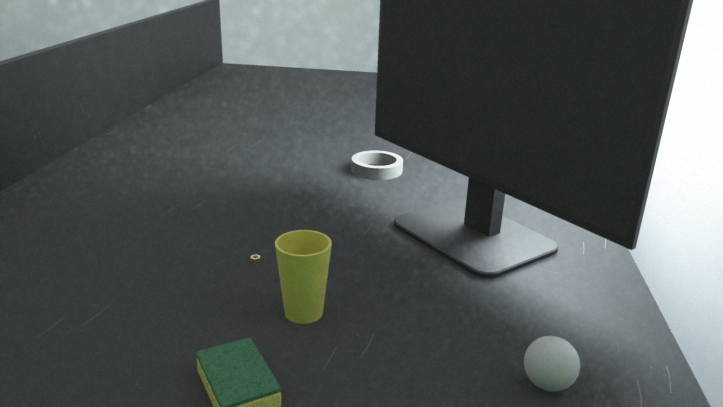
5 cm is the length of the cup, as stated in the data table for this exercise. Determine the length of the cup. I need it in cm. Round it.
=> 5 cm end to end.
